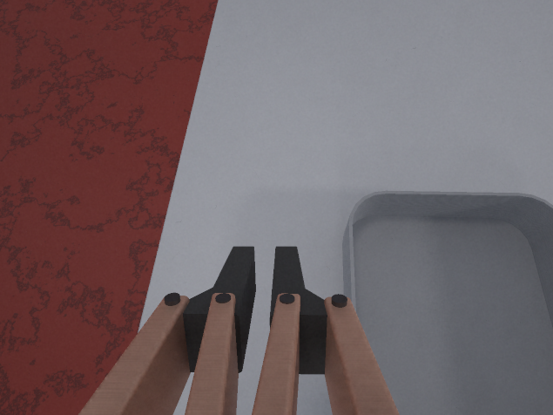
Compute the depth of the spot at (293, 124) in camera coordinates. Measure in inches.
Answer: Around 19.4 inches
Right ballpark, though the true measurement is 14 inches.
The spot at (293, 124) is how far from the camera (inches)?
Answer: 14 inches
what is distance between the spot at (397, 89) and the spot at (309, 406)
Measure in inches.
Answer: Around 12.4 inches
